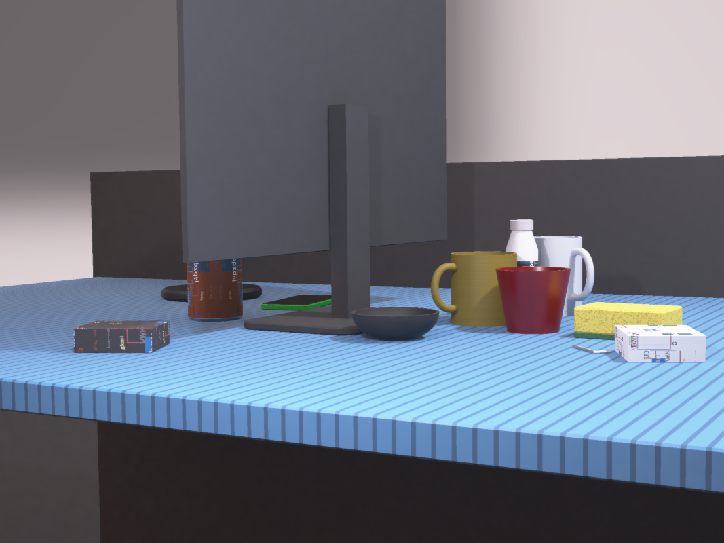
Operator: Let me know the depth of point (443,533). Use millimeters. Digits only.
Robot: 1988
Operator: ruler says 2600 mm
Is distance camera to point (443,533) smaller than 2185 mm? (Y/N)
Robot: N
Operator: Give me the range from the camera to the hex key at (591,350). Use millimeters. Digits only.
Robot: 1508
